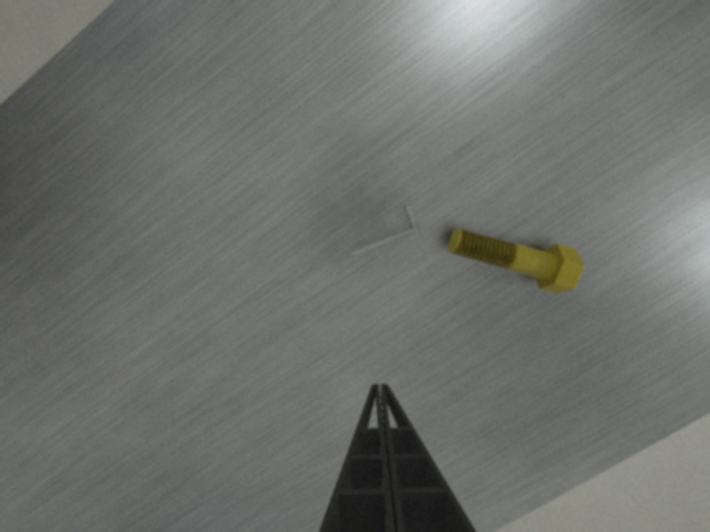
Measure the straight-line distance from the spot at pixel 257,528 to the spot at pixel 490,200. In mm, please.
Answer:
360 millimeters.
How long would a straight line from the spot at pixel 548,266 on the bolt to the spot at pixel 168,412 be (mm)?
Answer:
327 millimeters.
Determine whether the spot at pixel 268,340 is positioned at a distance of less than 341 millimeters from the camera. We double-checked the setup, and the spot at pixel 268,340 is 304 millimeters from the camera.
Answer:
Yes.
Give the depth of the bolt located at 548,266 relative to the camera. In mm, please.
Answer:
266 millimeters.
